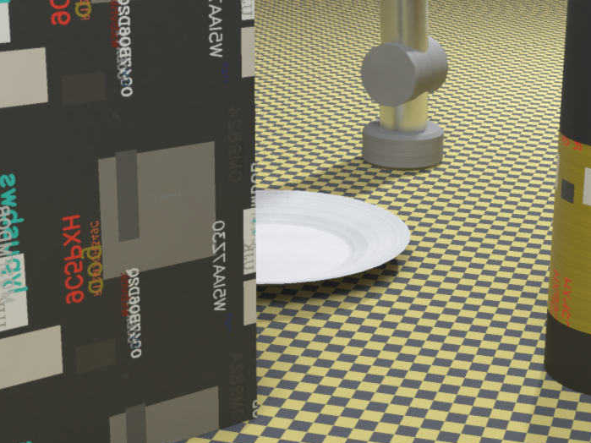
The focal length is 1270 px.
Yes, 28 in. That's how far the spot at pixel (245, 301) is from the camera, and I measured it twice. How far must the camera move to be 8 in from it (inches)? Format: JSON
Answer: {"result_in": 20}
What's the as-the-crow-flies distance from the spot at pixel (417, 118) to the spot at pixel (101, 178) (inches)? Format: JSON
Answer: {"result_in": 24.5}
